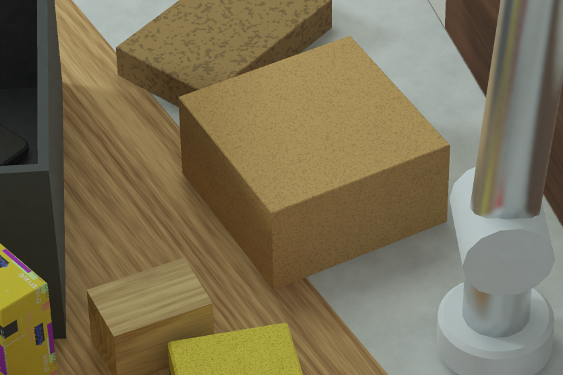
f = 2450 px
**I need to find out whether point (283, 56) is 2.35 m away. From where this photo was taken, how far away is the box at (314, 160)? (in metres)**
about 1.87 m

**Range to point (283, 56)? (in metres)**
about 2.07 m

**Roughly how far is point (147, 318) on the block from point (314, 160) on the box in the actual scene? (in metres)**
about 0.19 m

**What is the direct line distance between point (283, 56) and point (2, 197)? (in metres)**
about 0.4 m

